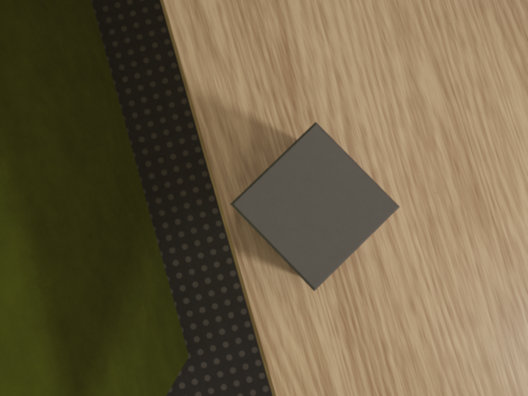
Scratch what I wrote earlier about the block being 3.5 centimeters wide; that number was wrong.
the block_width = 5 centimeters.
